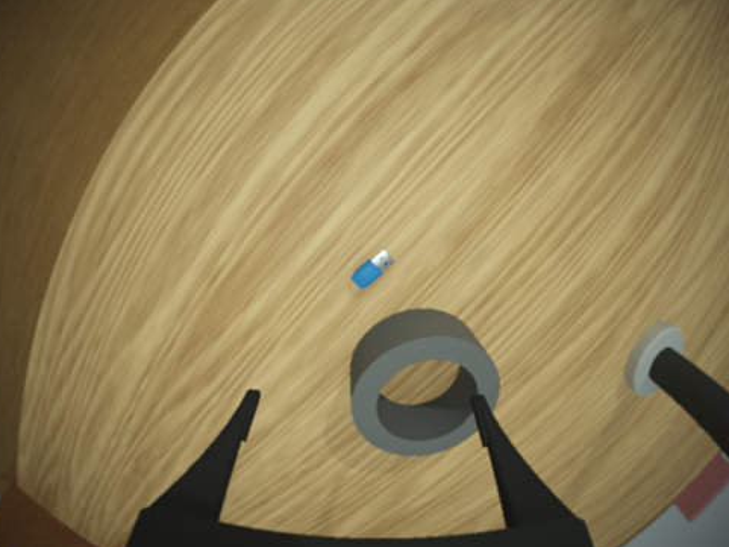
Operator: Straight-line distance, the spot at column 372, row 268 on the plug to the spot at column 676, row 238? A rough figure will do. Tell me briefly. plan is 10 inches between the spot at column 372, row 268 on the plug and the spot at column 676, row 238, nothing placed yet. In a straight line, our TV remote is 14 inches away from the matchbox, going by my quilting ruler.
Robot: 13 inches or so.
